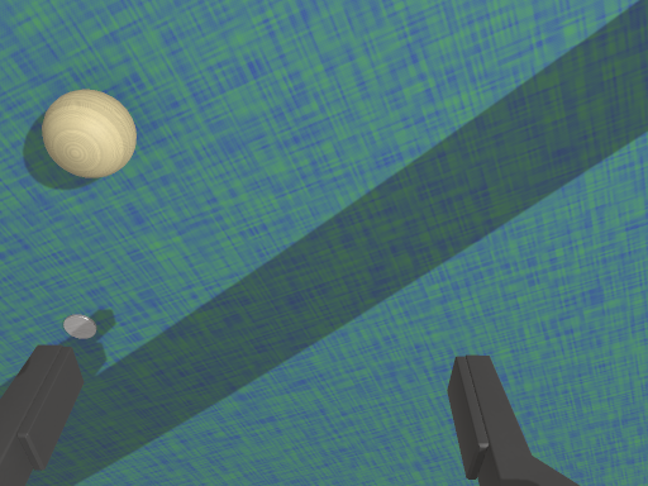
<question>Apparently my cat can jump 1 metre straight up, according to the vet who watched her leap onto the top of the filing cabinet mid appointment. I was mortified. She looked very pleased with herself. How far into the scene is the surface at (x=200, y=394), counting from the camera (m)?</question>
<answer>0.39 metres.</answer>
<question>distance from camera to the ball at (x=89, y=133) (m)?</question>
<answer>0.23 metres.</answer>
